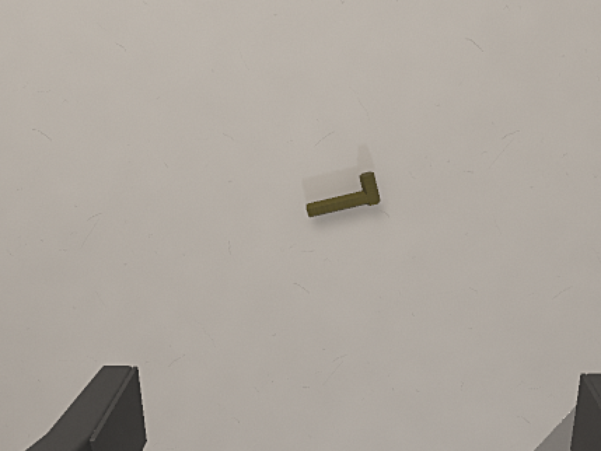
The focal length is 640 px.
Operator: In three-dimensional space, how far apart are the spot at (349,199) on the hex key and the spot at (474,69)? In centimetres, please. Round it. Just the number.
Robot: 11
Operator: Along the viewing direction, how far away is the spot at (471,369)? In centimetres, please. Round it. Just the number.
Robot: 45
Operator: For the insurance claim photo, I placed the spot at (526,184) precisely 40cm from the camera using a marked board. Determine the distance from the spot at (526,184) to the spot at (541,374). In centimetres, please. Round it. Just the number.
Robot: 14
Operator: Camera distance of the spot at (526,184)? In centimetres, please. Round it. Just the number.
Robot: 40
